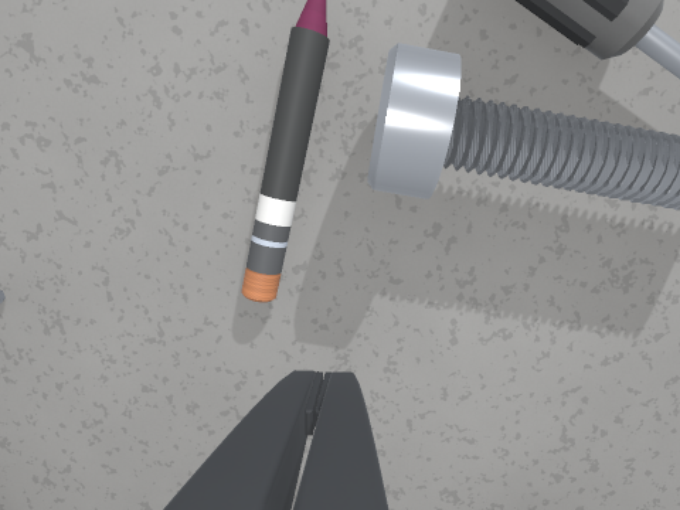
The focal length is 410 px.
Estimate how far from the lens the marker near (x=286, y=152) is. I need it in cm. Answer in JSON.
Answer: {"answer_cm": 12.2}
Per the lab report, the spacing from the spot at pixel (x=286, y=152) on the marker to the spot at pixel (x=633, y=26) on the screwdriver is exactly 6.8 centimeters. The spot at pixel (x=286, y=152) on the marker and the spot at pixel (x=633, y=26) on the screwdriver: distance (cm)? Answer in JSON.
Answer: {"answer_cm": 6.8}
